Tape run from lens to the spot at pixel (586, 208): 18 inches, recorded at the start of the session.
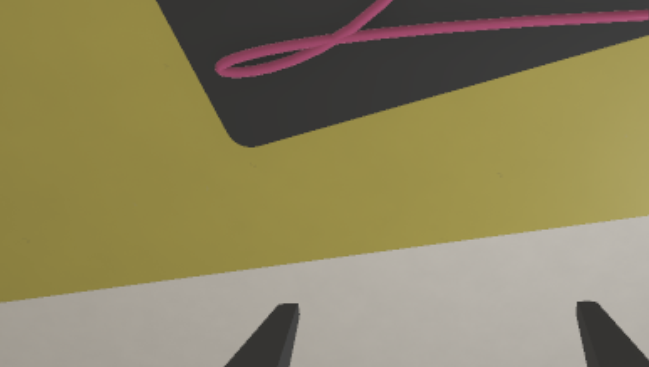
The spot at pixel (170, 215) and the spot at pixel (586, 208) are 12 inches apart.
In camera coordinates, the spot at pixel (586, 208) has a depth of 18 inches.
